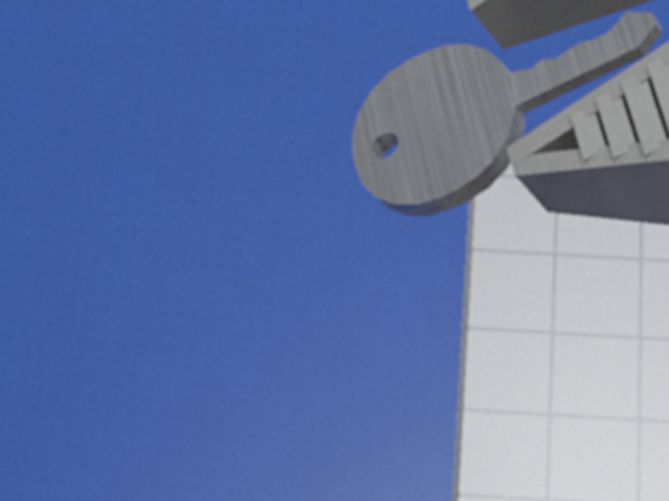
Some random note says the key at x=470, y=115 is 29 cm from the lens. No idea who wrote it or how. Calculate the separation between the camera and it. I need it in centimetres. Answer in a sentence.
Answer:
The range from the camera to the key at x=470, y=115 is 23.2 centimetres.
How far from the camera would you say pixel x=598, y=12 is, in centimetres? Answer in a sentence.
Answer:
The distance between the lens and pixel x=598, y=12 is 24 centimetres.
